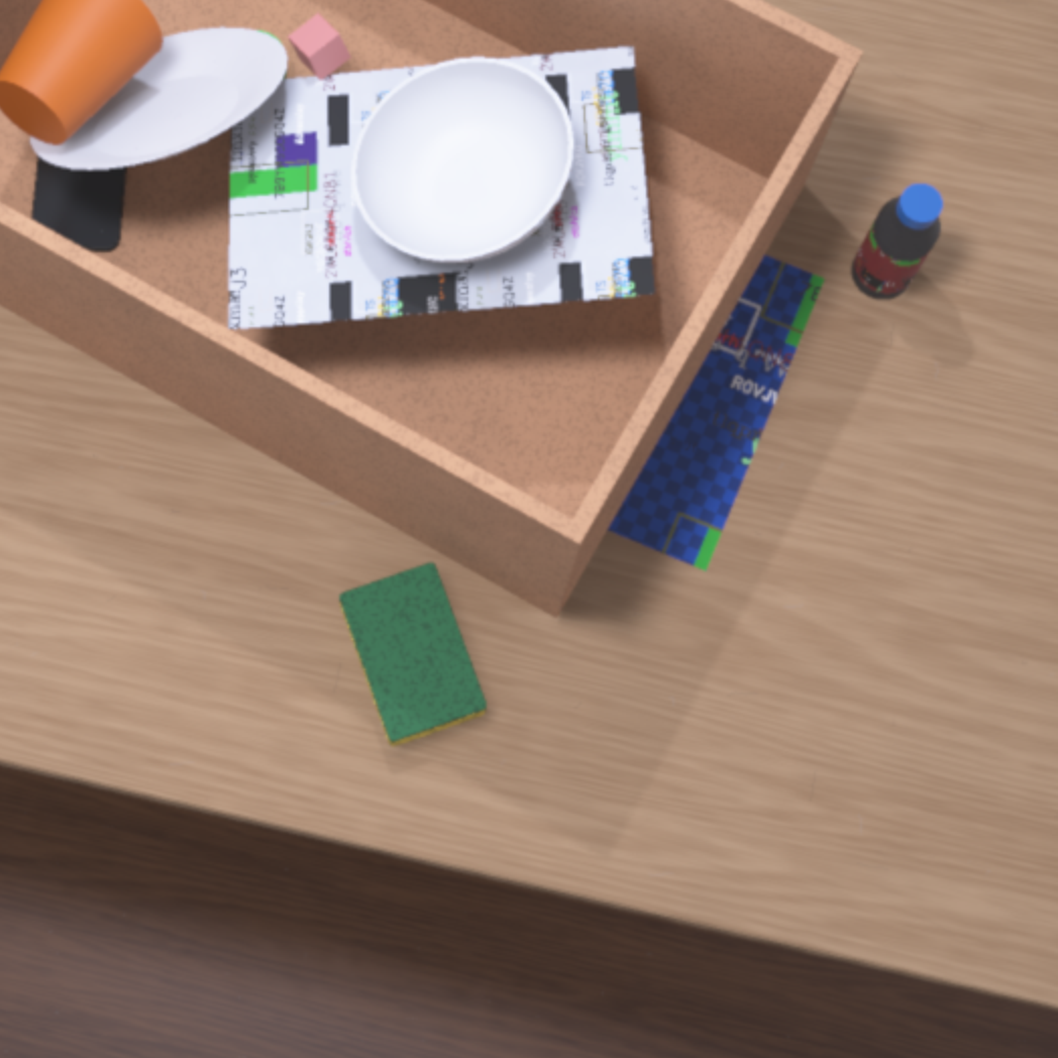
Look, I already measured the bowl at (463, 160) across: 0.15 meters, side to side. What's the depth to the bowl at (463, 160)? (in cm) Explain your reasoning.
Real span ≈ 15.0 cm (your figure)
Endpoints: (354, 160), (570, 160)
Span in pixels = 570 - 354 = 216 px
Focal length ≈ 2100 px
Depth = focal length * real span / span in pixels = 2100 * 15.0 / 216 = 145.8 cm
